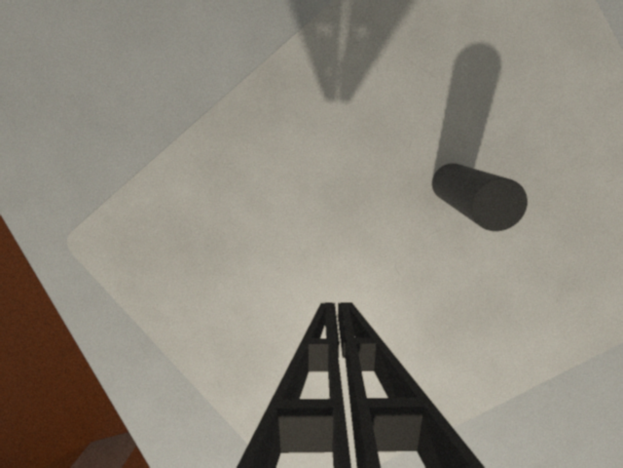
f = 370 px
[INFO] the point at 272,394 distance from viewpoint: 0.294m
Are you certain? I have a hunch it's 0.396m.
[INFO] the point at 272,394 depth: 0.294m
